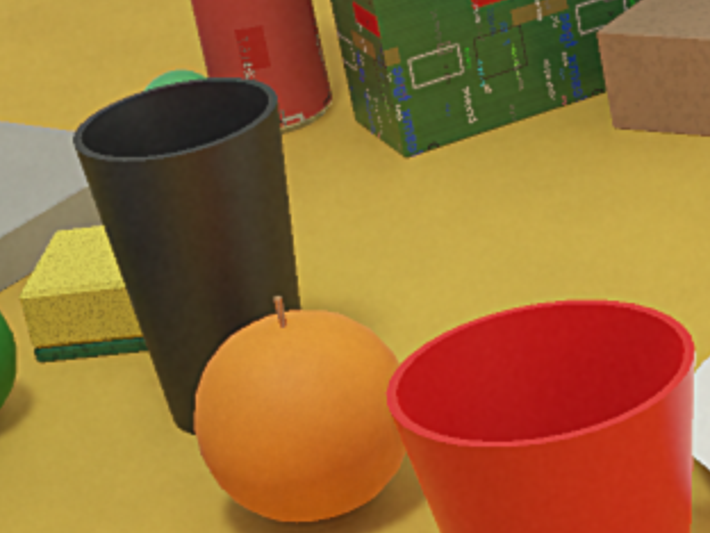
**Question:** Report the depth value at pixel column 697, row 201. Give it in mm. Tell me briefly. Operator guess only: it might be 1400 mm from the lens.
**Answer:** The distance between the lens and pixel column 697, row 201 is 1155 mm.

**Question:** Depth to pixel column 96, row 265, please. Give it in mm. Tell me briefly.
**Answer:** Measured from the camera, pixel column 96, row 265 is 1134 mm away.

